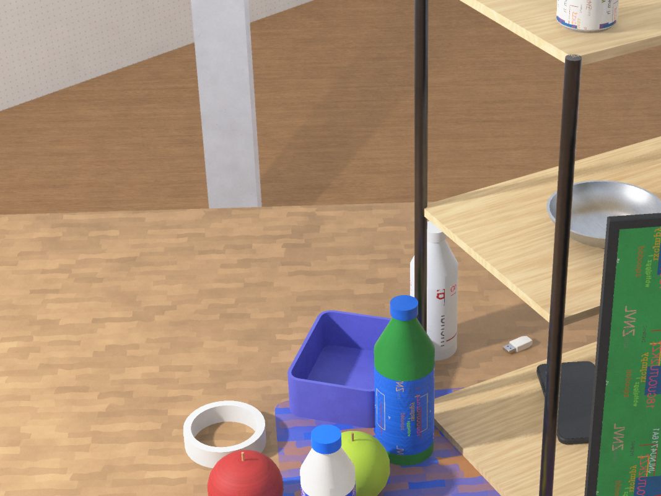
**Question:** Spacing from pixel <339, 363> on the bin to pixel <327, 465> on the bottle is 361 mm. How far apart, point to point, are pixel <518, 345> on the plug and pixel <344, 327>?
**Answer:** around 217 mm

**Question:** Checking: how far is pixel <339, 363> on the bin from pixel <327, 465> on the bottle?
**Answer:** 361 mm

